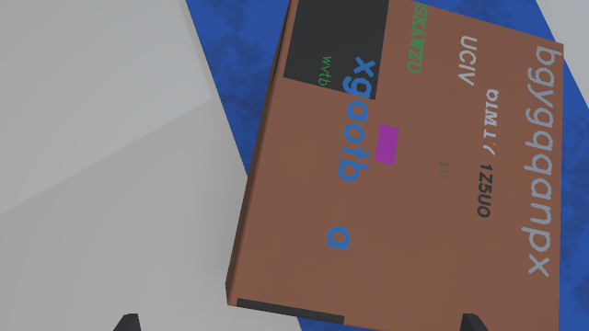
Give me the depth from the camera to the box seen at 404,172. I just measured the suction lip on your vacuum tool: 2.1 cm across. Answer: 16.4 cm
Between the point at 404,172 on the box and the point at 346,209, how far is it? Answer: 3 cm
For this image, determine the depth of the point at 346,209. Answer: 15.7 cm
